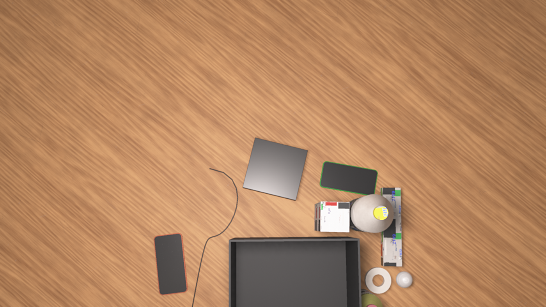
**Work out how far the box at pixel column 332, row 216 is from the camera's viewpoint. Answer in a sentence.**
The distance from the camera to the box at pixel column 332, row 216 is 1.35 metres.

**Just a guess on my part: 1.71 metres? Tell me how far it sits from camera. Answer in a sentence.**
The box at pixel column 332, row 216 sits 1.35 metres from the camera.

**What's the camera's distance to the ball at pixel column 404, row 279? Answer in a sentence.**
The z-distance from the camera to the ball at pixel column 404, row 279 is 1.48 metres.

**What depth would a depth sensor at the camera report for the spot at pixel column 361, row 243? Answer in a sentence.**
The range from the camera to the spot at pixel column 361, row 243 is 1.53 metres.

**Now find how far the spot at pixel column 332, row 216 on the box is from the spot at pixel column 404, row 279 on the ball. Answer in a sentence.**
Taking depth into account, the spot at pixel column 404, row 279 on the ball and the spot at pixel column 332, row 216 on the box are 0.3 metres apart.

